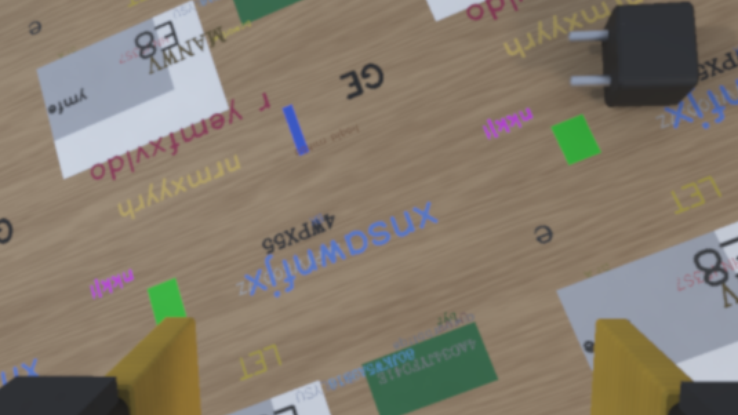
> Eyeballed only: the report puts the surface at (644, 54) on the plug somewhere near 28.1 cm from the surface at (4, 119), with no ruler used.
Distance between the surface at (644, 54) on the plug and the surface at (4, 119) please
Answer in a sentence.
Measured in 3D, the distance from the surface at (644, 54) on the plug to the surface at (4, 119) is 28.8 cm.
